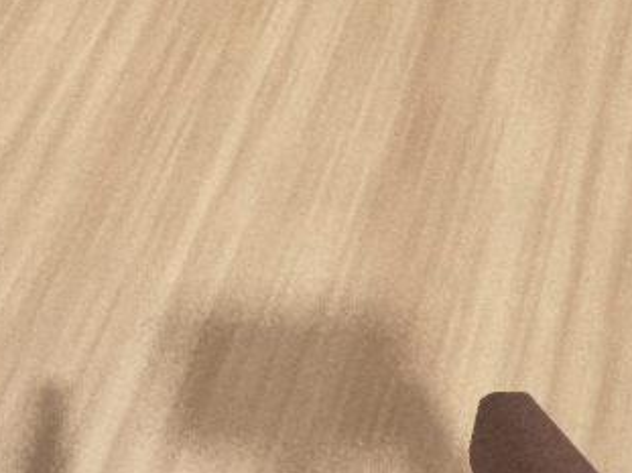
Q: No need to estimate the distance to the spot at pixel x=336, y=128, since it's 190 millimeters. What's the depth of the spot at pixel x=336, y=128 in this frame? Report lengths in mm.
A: 190 millimeters
